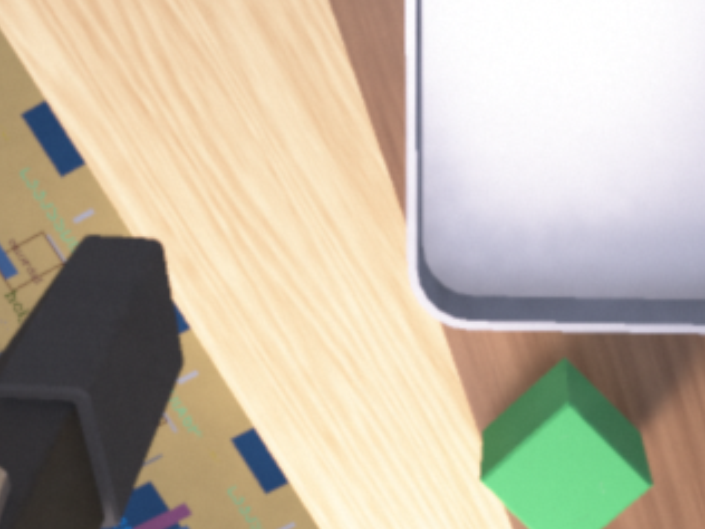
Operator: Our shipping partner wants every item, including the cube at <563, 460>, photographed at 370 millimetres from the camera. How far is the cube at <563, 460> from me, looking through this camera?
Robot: 419 millimetres
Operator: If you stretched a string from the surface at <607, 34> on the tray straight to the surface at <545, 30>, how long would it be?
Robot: 24 millimetres
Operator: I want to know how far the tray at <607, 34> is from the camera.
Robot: 415 millimetres
